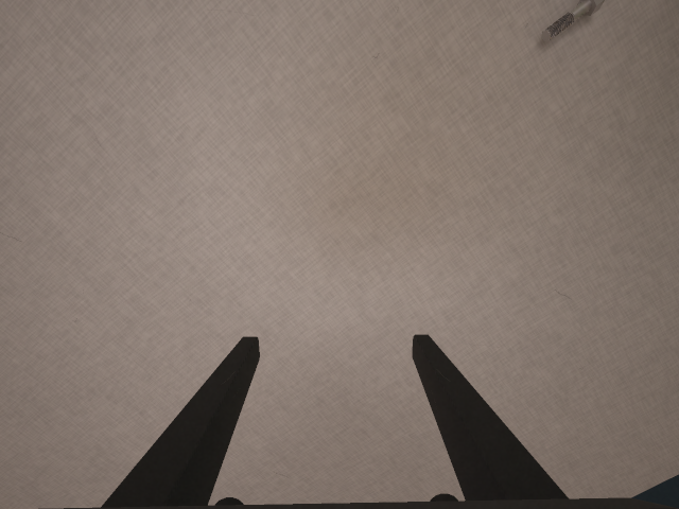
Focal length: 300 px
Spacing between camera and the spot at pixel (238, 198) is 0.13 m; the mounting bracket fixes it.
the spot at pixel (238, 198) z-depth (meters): 0.13
